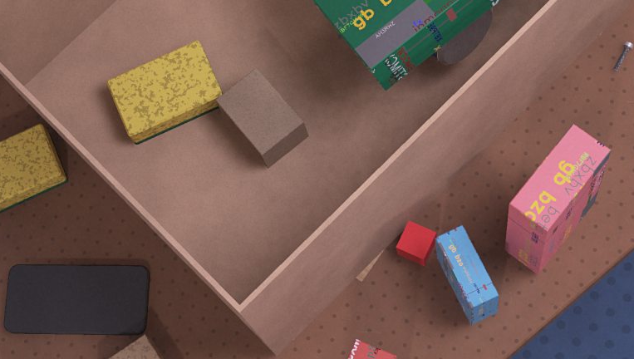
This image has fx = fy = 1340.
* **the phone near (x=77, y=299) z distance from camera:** 52 inches
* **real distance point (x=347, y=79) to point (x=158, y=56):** 8 inches
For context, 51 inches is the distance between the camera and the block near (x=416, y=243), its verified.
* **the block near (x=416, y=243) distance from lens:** 51 inches
